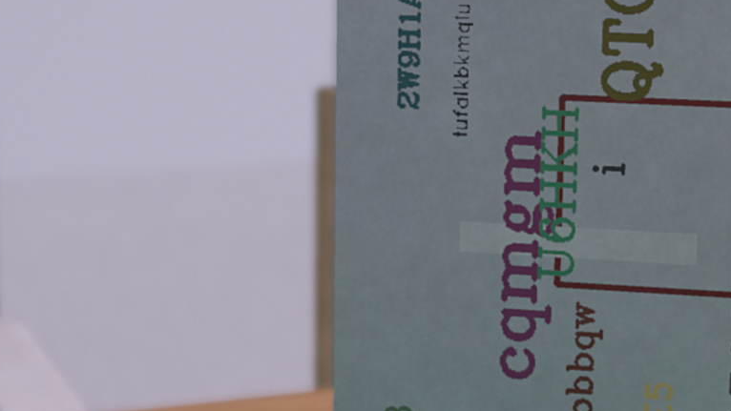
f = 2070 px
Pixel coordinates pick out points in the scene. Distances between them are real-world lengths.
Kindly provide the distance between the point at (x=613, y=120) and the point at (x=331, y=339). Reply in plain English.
The distance is about 1803 mm.

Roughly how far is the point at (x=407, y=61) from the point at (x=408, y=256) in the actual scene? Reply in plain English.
Straight line: 28 mm.

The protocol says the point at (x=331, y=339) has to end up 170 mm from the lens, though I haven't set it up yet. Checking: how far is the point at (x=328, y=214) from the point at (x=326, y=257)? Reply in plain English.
That's roughly 46 mm.

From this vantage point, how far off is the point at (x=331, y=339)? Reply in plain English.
That's 2081 mm.

